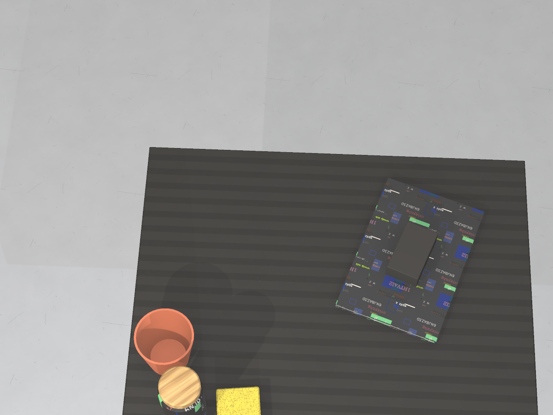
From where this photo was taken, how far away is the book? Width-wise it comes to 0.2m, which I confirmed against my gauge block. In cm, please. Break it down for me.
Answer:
Physical span ≈ 20.0 cm (your figure)
Edge pixels: (362, 241), (459, 277)
Apparent span = √((459 - 362)² + (277 - 241)²) = 103 px
Focal length ≈ 1250 px
Depth = focal length · physical span / apparent span = 1250 · 20.0 / 103 = 242.7 cm
